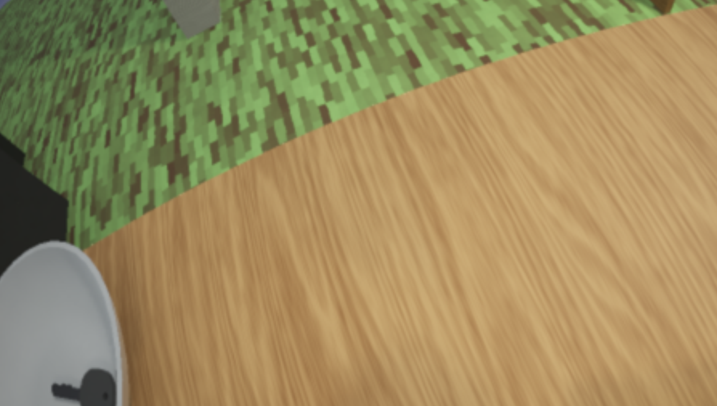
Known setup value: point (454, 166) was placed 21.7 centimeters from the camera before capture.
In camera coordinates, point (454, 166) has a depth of 21.7 centimeters.
